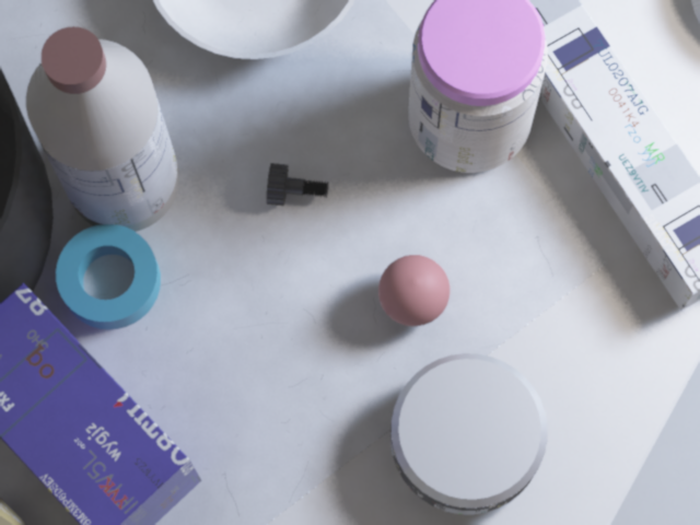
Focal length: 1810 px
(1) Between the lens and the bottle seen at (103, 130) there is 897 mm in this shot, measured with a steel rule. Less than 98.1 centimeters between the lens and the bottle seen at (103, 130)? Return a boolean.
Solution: True
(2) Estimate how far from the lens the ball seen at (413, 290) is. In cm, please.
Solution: 98.4 centimeters.
